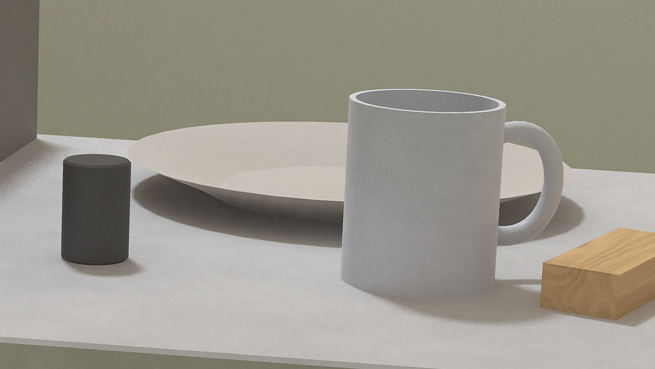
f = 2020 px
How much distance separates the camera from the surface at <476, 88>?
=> around 376.1 centimetres
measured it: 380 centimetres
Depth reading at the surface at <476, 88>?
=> 380 centimetres
